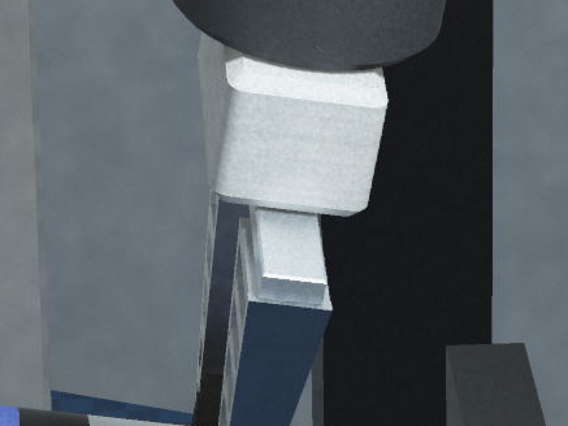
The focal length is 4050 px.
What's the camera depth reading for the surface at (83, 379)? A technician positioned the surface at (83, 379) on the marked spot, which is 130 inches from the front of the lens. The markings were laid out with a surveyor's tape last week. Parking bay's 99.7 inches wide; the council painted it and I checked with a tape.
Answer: 130 inches
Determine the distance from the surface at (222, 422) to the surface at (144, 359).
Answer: approx. 92.6 inches
